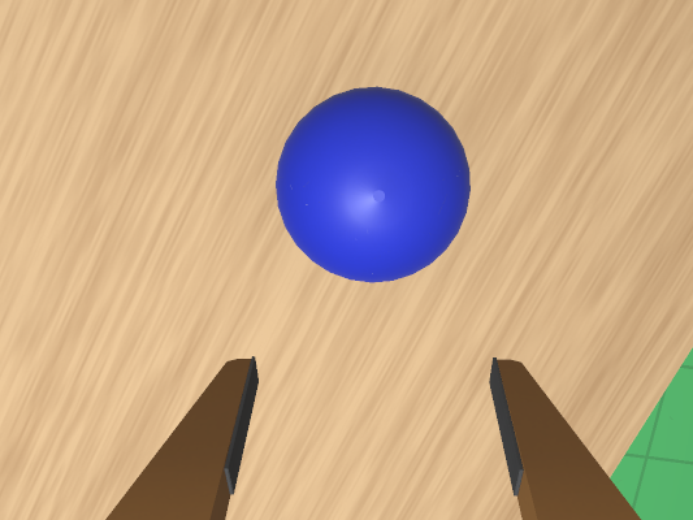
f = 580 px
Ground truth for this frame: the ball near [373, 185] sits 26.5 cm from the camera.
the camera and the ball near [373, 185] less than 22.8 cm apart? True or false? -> false
